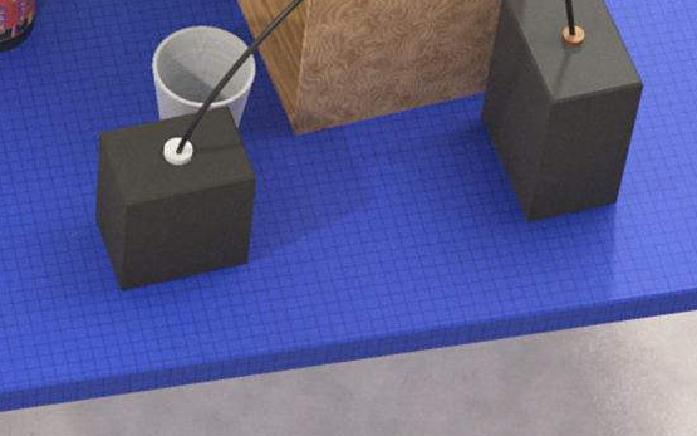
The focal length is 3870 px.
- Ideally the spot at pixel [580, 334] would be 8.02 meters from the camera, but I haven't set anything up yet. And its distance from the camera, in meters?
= 3.88
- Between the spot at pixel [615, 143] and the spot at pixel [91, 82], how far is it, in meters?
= 0.42
